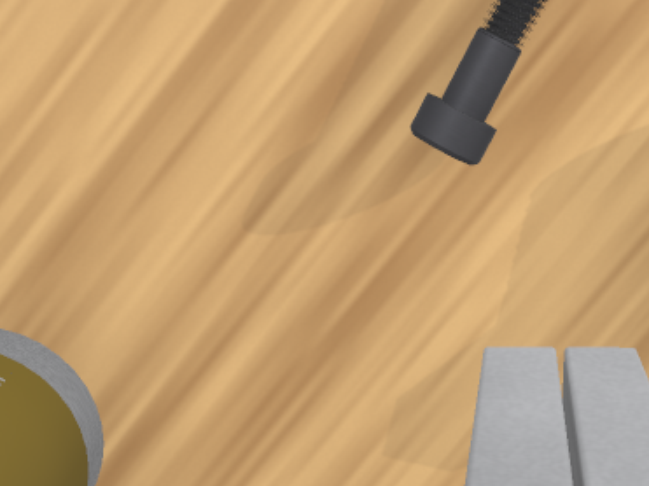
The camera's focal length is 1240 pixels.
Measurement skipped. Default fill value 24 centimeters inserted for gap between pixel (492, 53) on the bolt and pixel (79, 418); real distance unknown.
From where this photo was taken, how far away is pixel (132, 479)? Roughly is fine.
Approximately 27 centimeters
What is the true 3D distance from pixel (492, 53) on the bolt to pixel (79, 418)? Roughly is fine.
Approximately 11 centimeters
